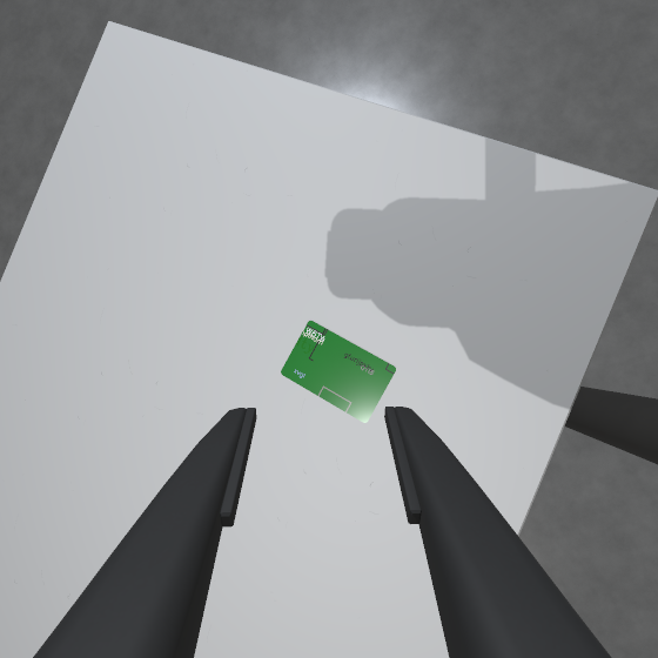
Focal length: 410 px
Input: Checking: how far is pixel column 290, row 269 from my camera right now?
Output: 14.1 in
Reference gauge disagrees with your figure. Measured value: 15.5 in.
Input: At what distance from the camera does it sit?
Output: 15.5 in
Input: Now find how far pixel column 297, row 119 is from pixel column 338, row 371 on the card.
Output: 9.9 in
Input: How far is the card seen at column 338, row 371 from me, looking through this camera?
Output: 14.9 in
